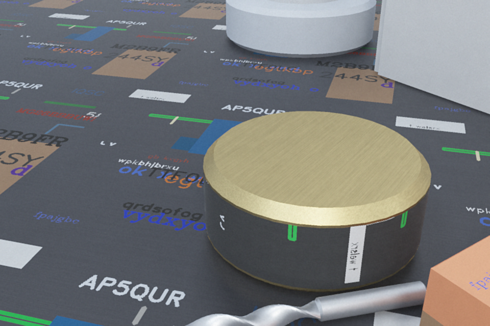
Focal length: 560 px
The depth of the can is 7.1 inches.
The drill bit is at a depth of 7 inches.
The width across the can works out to 3.1 inches.
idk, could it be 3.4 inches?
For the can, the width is 3.1 inches.
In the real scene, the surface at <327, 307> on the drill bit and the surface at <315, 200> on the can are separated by 1.3 inches, point to point.
